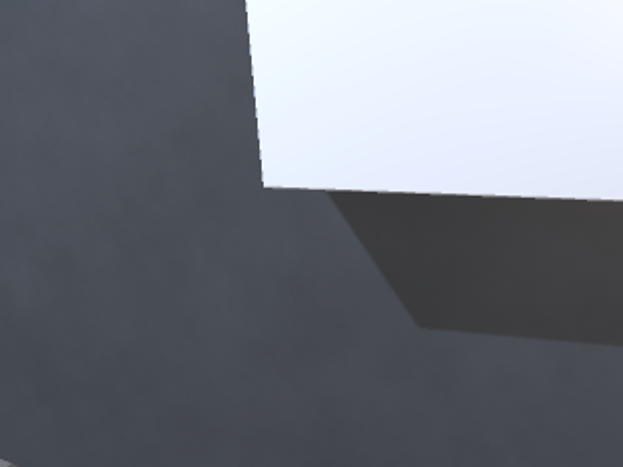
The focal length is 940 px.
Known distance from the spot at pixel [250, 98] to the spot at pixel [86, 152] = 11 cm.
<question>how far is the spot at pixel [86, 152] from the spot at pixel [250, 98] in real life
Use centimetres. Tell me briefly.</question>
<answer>Going straight from the spot at pixel [250, 98] to the spot at pixel [86, 152] covers 11 cm.</answer>
